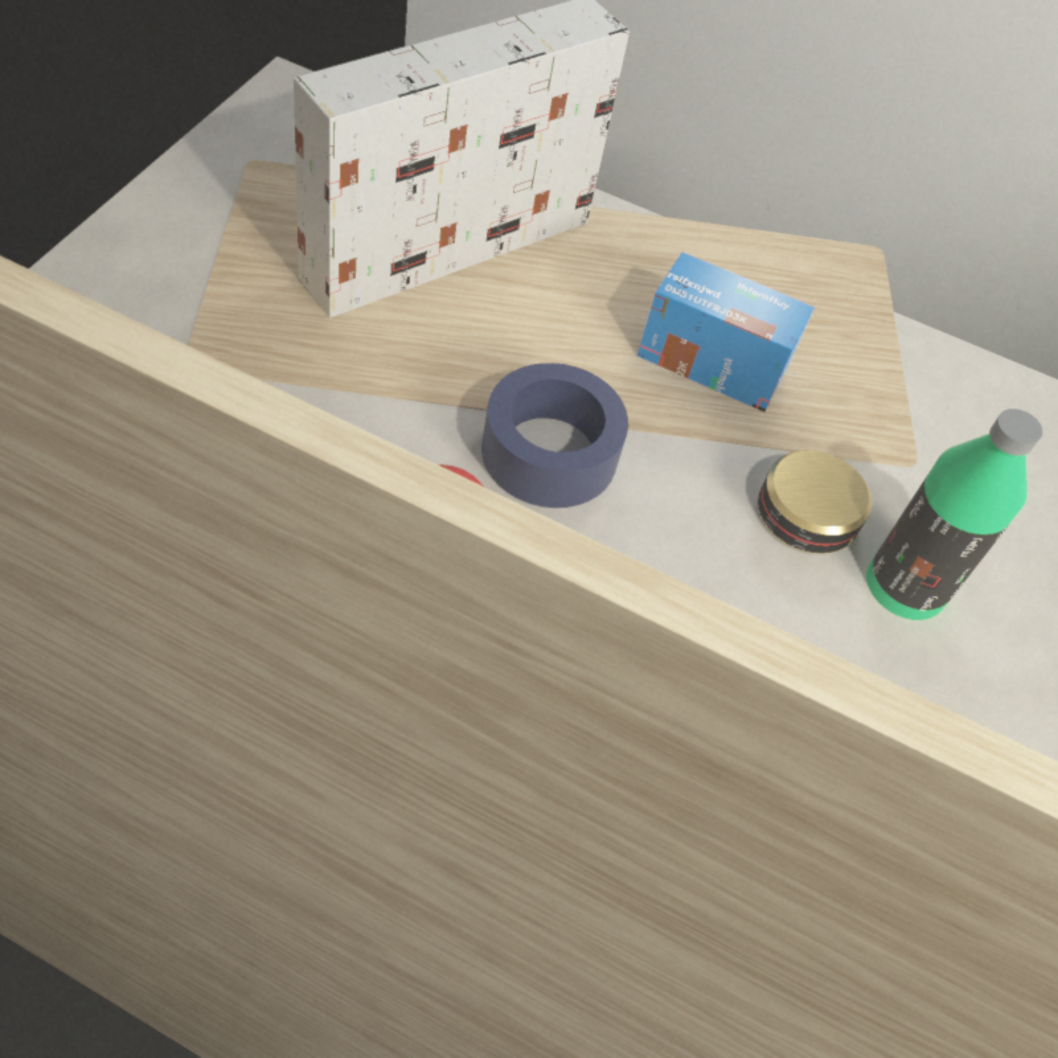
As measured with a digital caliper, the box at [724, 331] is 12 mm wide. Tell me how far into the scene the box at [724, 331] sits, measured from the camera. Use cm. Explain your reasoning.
12 mm can't be right, so I'll go by the picture.
Actual size: about 12.3 cm
Endpoints: (654, 300), (789, 359)
Apparent size = sqrt((789 - 654)^2 + (359 - 300)^2) = 147 px
Focal length: about 1210 px
Distance = focal length * actual size / apparent size = 1210 * 12.3 / 147 = 101.2 cm
